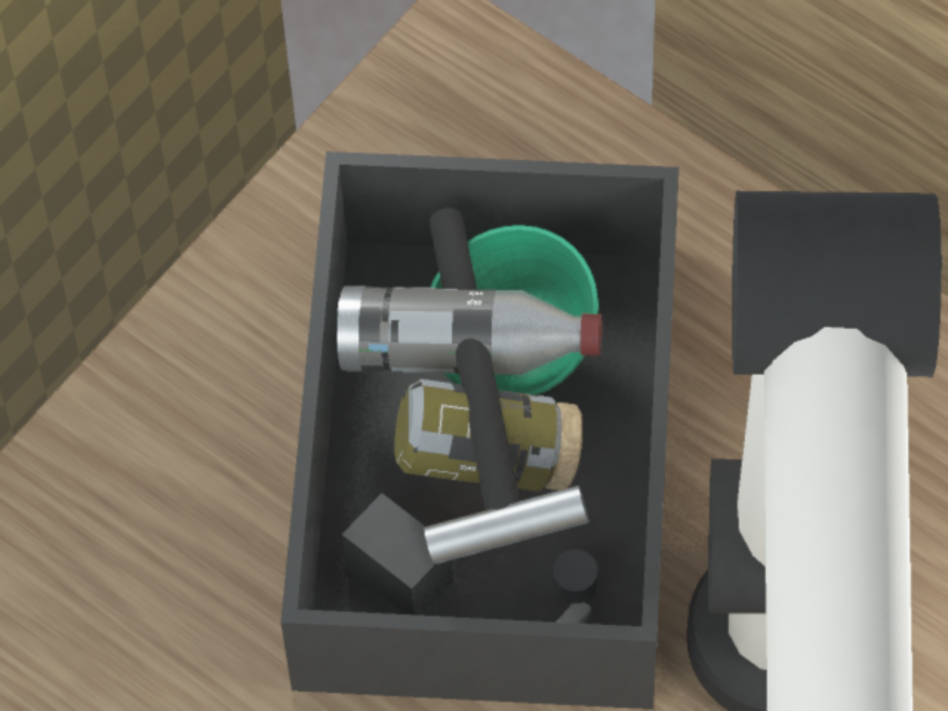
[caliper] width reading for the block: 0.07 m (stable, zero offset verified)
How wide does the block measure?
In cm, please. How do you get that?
Real span = 7.0 cm (given)
There's nothing to calculate: the width is 7.0 cm.
